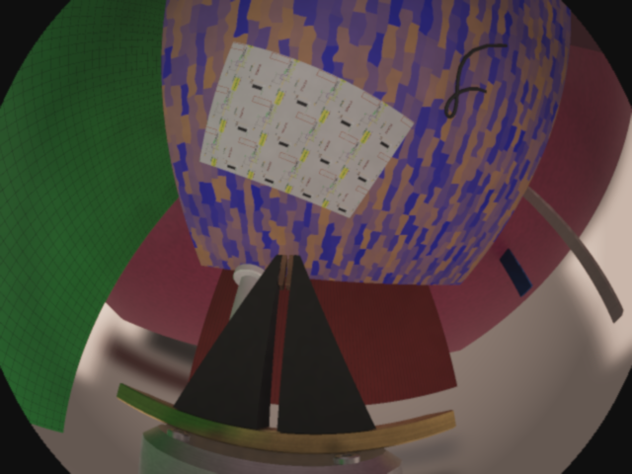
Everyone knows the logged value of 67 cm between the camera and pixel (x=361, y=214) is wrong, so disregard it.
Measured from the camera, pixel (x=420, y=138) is 28.9 cm away.
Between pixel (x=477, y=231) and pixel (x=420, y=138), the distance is 29.6 cm.
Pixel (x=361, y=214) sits 39.4 cm from the camera.
